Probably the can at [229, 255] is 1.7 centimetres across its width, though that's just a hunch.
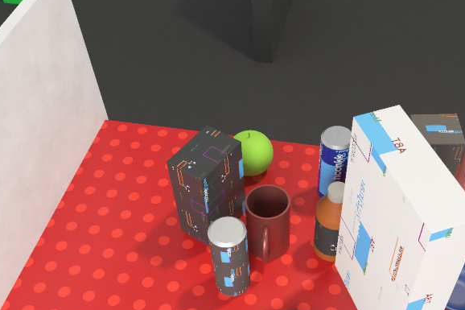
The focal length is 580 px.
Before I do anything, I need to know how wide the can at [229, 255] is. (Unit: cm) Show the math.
Depth ≈ 80.0 cm
Edges: (212, 258), (247, 253)
Size in the image = sqrt((247 - 212)^2 + (258 - 253)^2) = 35 px
True size = depth * size in the image / focal length = 80.0 * 35 / 580 = 4.8 cm
